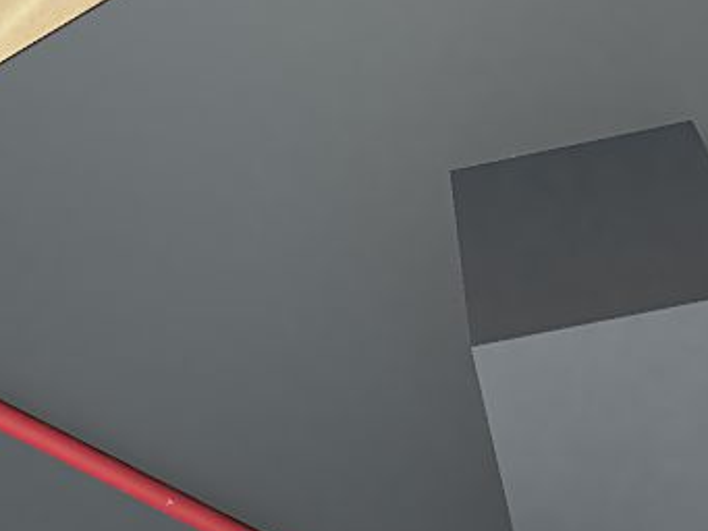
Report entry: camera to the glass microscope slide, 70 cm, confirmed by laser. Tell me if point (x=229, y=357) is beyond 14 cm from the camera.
Yes.
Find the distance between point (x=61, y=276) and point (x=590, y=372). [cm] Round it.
About 8 cm.
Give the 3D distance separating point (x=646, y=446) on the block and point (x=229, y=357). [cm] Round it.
About 7 cm.
